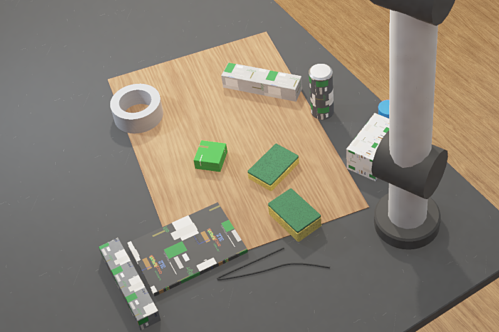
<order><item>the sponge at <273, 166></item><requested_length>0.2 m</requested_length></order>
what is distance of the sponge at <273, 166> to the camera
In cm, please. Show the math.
Actual size ~ 10.4 cm
Edges: (257, 183), (289, 150)
Size in pixels = sqrt((289 - 257)**2 + (183 - 150)**2) = 46 px
Focal length ~ 940 px
Depth = focal length * actual size / size in pixels = 940 * 10.4 / 46 = 212.5 cm
